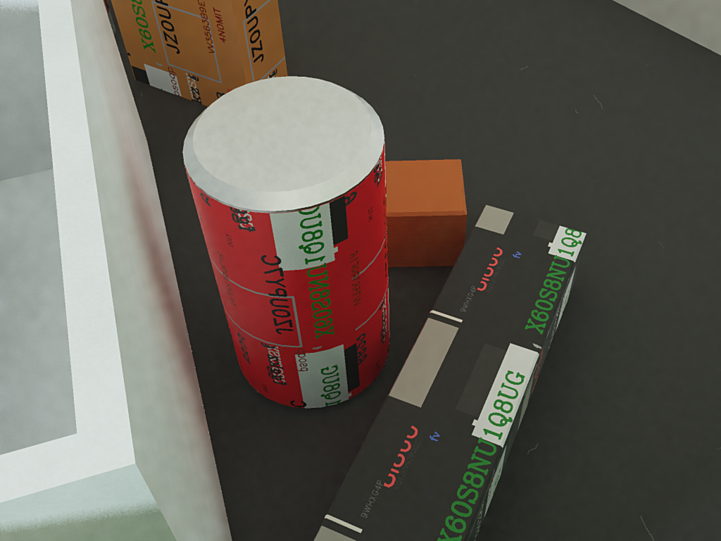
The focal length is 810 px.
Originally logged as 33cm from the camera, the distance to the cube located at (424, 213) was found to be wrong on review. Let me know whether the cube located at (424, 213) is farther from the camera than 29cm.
yes
